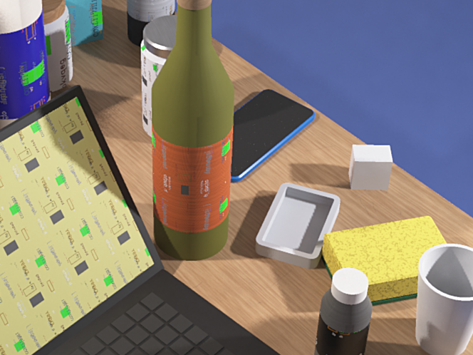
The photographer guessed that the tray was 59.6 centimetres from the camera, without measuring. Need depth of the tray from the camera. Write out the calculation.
Actual size ≈ 6.1 cm
Endpoints: (267, 213), (324, 235)
Size in the image = √((324 − 267)² + (235 − 213)²) = 61 px
Focal length ≈ 1080 px
Depth = focal length × actual size / size in the image = 1080 × 6.1 / 61 = 108.0 cm
